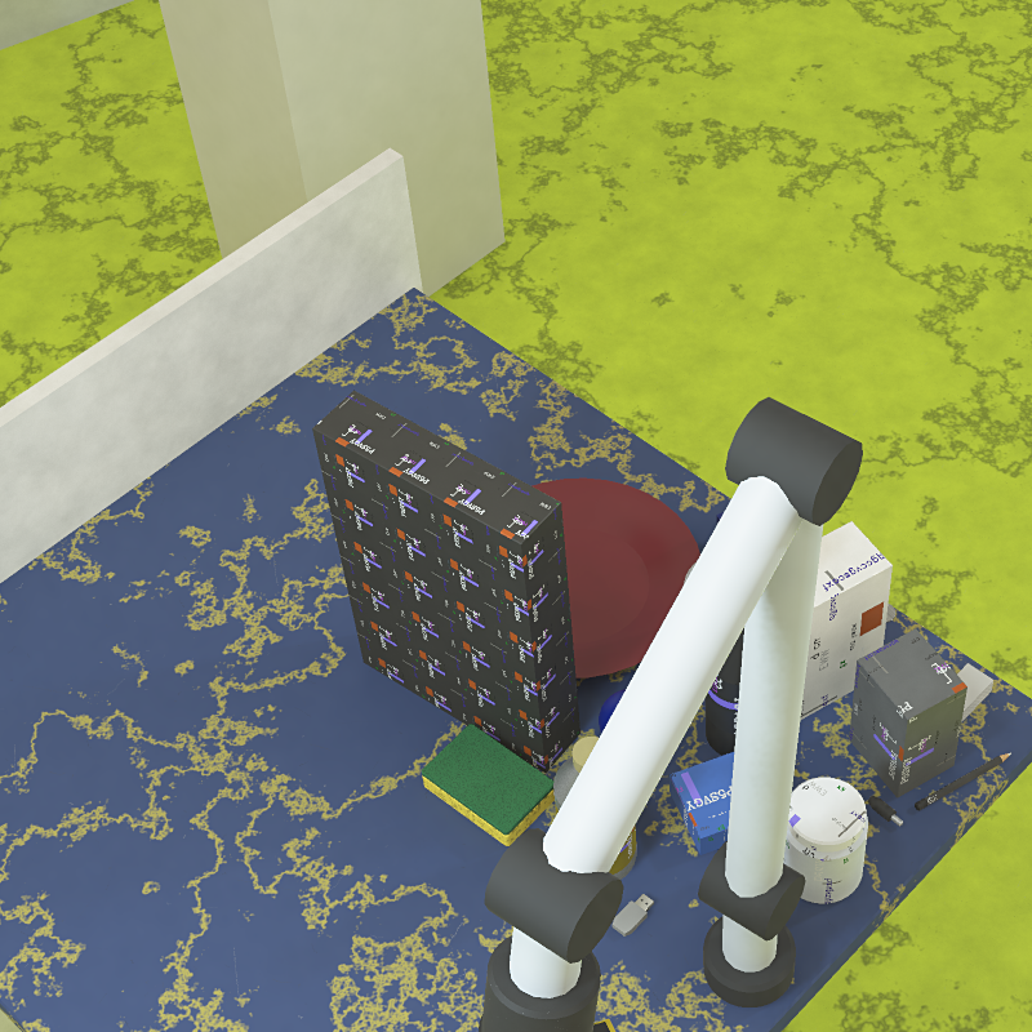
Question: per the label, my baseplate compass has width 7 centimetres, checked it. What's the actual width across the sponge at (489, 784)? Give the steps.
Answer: Distance from the camera ~ 176.3 cm
Edges: (465, 816), (511, 752)
Apparent size = sqrt((511 - 465)**2 + (816 - 752)**2) = 79 px
Focal length ~ 2030 px
Real size = distance from the camera * apparent size / focal length = 176.3 * 79 / 2030 = 6.9 cm
